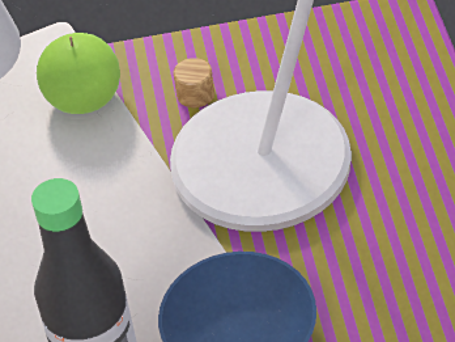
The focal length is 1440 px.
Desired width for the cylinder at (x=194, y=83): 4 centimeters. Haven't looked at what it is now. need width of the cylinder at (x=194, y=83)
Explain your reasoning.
Distance ≈ 126.8 cm
Edges: (176, 85), (212, 80)
Span in the image = sqrt((212 - 176)^2 + (85 - 80)^2) = 36 px
Physical span = distance * span in the image / focal length = 126.8 * 36 / 1440 = 3.2 cm
